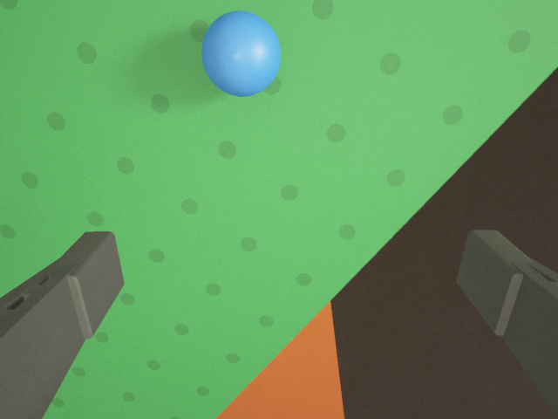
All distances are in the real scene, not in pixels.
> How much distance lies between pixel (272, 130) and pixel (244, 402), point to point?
From pixel (272, 130) to pixel (244, 402) it is 142.7 centimetres.
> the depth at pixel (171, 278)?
Relative to the camera, pixel (171, 278) sits at a depth of 30.4 centimetres.
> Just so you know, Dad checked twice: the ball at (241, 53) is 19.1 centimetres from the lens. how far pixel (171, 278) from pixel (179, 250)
In the real scene, pixel (171, 278) and pixel (179, 250) are separated by 2.7 centimetres, point to point.
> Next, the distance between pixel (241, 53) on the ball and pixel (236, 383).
The Euclidean distance from pixel (241, 53) on the ball to pixel (236, 383) measures 29 centimetres.
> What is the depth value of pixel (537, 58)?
Pixel (537, 58) has a depth from the camera of 22.5 centimetres.
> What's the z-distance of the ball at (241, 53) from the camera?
The range from the camera to the ball at (241, 53) is 19.1 centimetres.
